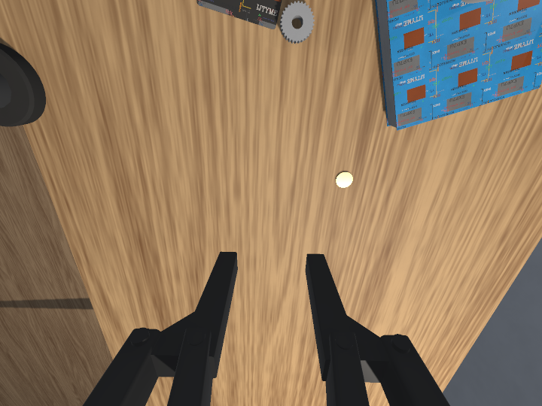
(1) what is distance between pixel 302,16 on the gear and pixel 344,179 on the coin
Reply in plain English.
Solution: About 7.8 in.
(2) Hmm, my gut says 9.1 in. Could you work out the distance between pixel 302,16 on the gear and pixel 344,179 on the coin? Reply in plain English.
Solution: Around 7.8 in.
